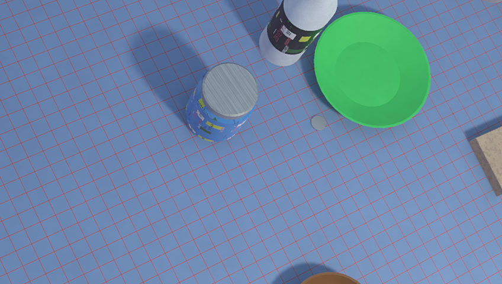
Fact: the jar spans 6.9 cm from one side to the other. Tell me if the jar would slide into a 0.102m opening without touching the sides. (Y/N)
Y.
